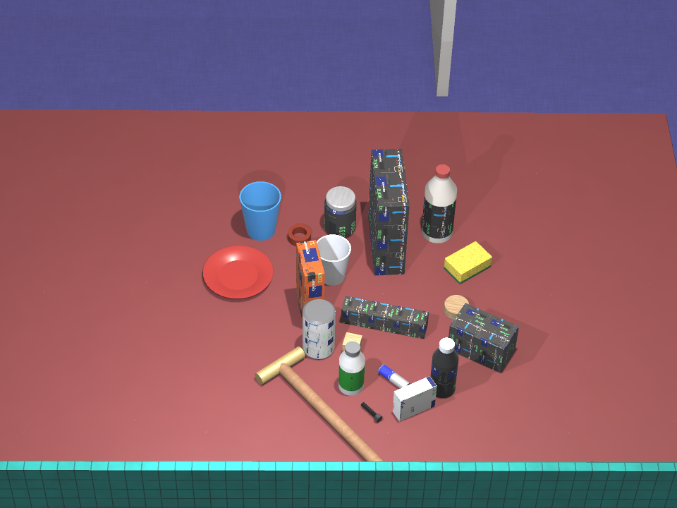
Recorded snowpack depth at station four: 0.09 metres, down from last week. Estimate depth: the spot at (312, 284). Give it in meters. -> 3.33 metres.
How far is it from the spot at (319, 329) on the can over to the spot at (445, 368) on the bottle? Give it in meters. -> 0.27 metres.
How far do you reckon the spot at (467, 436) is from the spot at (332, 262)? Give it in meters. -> 0.47 metres.
